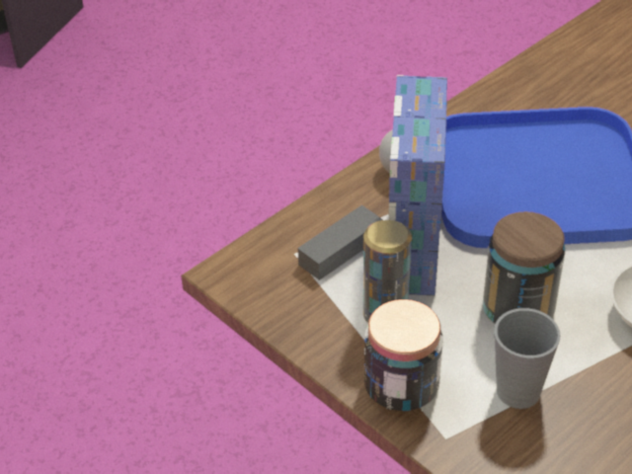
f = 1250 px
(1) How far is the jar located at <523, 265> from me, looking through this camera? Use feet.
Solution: approximately 4.5 ft
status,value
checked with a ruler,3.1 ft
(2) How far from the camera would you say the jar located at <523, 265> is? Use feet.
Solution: 3.1 ft
